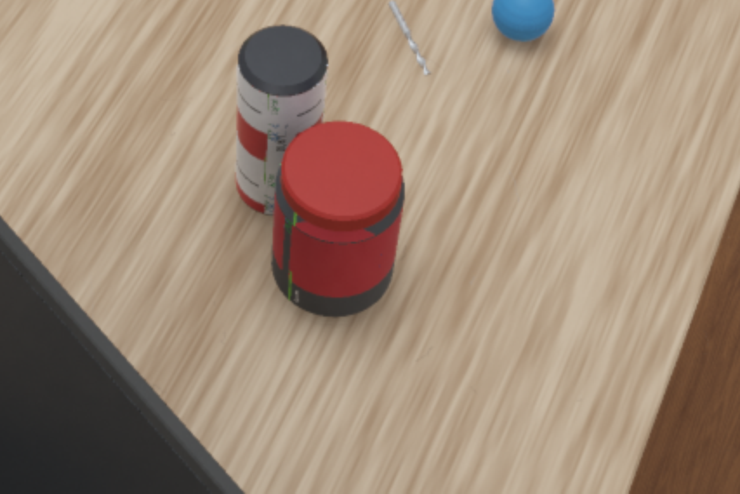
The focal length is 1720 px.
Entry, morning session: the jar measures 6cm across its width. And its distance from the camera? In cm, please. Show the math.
Physical size ≈ 6.0 cm (given)
Edge pixels: (275, 216), (400, 222)
Size in pixels = √((400 - 275)² + (222 - 216)²) = 125 px
Distance = focal length · physical size / size in pixels = 1720 · 6.0 / 125 = 82.6 cm
